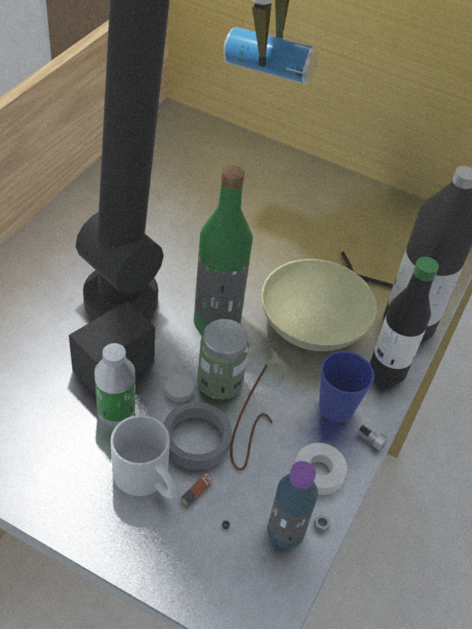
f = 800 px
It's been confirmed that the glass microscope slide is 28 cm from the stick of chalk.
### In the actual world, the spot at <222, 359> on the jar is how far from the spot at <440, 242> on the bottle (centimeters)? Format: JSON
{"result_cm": 34.7}

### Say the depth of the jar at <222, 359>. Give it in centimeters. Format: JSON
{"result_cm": 111.2}

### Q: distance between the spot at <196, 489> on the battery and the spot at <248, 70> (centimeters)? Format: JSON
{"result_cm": 84.9}

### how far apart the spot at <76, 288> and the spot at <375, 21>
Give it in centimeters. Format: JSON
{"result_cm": 67.1}

